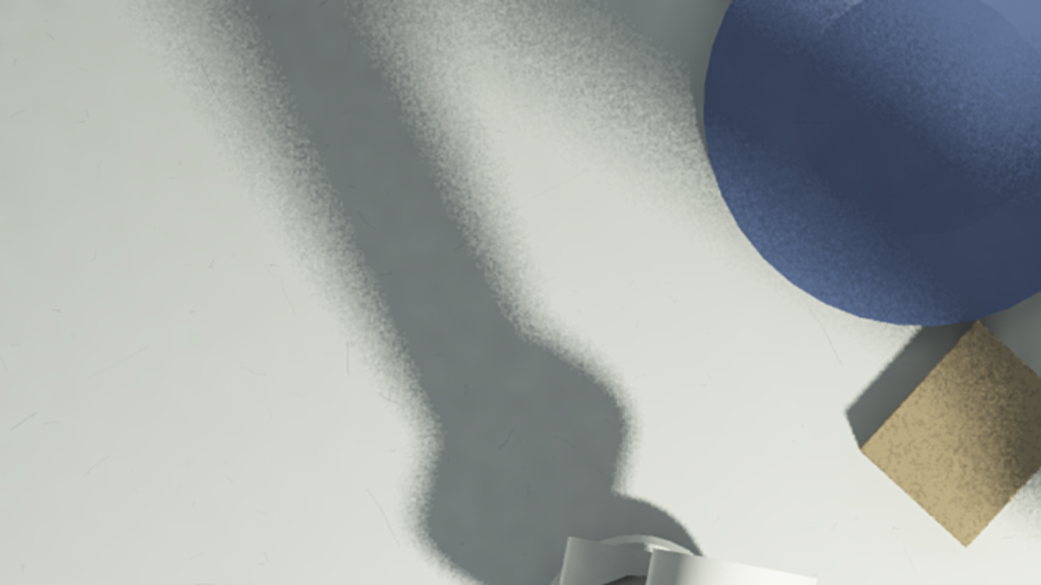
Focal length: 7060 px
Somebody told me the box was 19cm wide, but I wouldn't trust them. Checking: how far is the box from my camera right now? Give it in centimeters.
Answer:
366cm.
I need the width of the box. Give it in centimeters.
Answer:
9cm.
